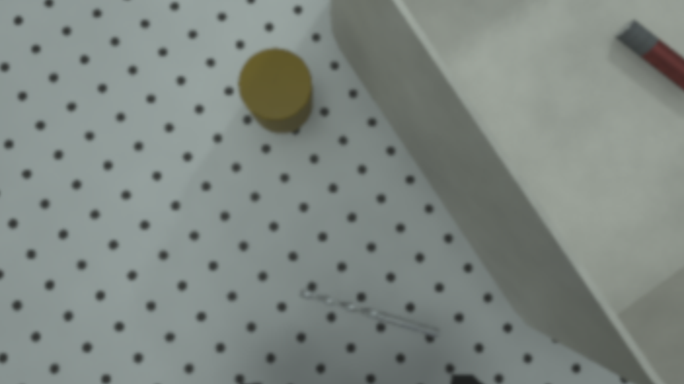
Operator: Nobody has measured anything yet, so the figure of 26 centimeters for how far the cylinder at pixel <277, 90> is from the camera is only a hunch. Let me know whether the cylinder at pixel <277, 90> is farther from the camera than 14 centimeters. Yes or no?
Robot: Yes
